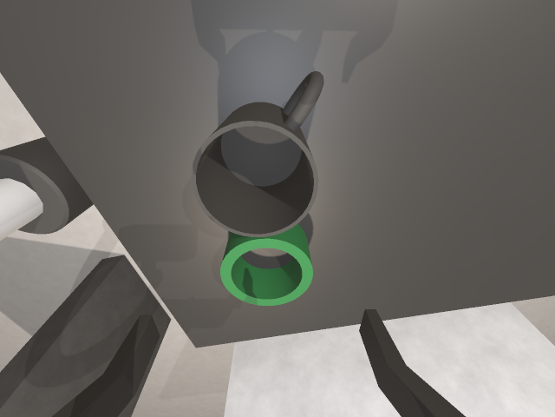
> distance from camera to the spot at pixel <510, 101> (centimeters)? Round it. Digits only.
22
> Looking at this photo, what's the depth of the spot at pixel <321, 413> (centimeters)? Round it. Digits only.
45
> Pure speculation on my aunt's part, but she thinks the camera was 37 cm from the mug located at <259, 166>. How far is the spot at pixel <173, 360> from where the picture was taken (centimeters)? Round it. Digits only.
190
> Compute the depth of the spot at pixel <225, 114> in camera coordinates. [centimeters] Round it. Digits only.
22
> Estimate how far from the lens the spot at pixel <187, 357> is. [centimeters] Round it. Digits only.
188
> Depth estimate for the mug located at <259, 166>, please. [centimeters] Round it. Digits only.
24
